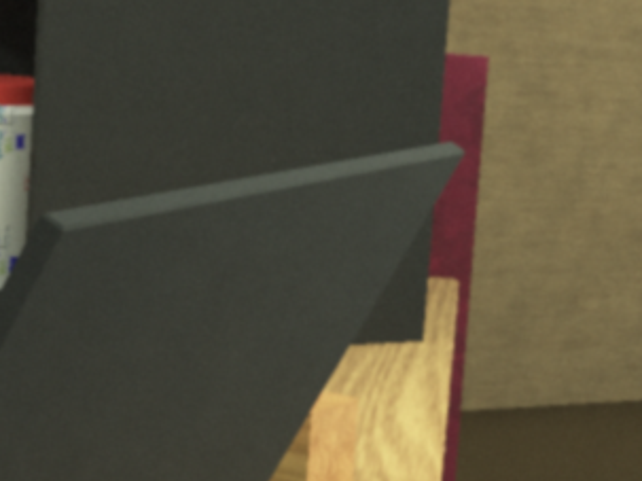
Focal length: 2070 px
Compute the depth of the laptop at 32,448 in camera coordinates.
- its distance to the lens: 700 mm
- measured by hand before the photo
700 mm
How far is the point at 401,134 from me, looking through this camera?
1524 mm
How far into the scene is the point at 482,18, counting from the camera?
4755 mm
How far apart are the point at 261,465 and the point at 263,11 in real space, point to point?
547 mm
